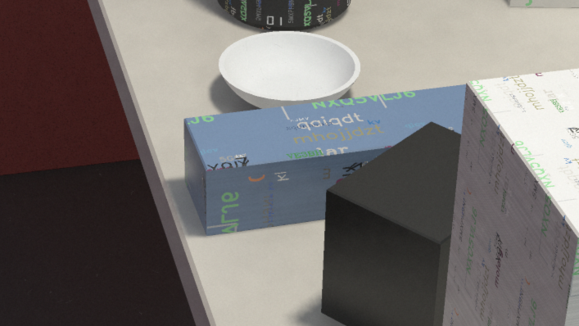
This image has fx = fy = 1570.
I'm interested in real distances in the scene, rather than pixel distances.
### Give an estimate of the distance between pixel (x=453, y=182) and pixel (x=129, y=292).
1.557 meters

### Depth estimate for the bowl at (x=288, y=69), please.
0.892 meters

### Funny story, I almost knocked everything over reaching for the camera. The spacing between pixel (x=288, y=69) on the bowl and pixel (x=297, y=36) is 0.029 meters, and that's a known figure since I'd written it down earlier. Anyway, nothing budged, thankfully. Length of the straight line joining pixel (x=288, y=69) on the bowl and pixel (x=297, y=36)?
0.029 meters

